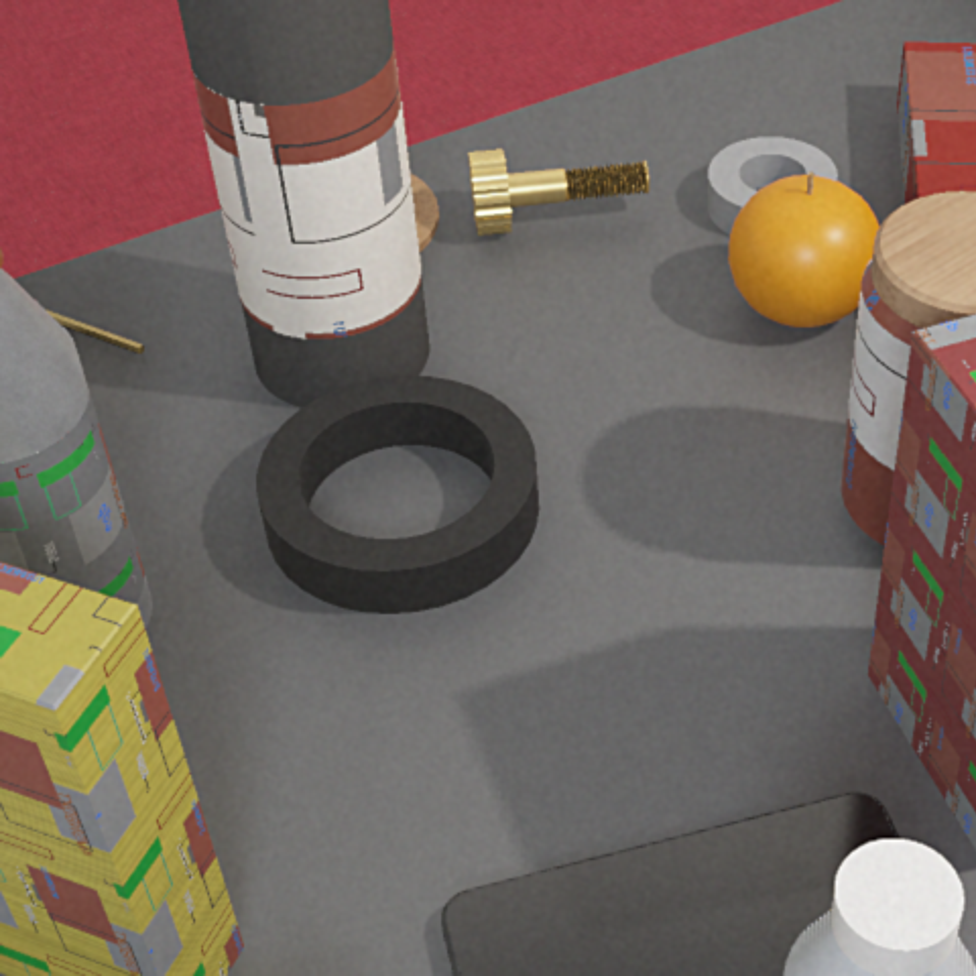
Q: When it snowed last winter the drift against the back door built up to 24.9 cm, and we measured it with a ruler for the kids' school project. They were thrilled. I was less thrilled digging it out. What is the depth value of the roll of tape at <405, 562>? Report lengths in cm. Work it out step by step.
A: True size ≈ 10.7 cm
Endpoints: (257, 495), (537, 495)
Size in the image = 537 − 257 = 280 px
Focal length ≈ 1780 px
Distance from the camera = focal length × true size / size in the image = 1780 × 10.7 / 280 = 68.0 cm
